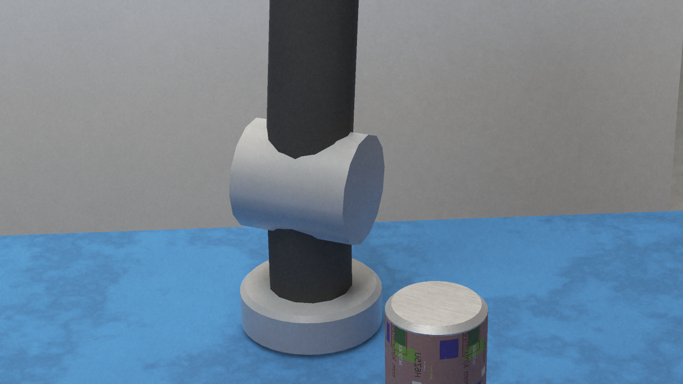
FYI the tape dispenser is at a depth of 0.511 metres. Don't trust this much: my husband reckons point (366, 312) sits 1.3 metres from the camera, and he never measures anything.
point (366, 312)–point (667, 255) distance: 0.288 metres
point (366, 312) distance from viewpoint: 1.216 metres
